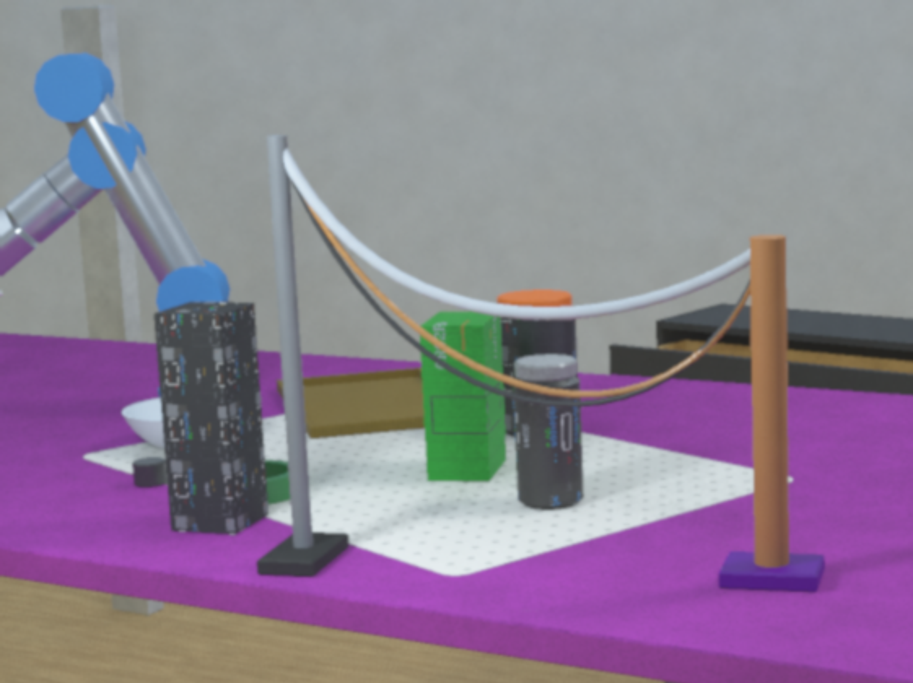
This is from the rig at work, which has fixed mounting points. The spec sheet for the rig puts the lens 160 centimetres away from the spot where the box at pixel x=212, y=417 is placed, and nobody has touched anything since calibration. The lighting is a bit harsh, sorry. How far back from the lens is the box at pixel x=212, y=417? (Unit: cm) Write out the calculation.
Distance = 160.0 cm (given)
There's nothing to calculate: the depth is 160.0 cm.
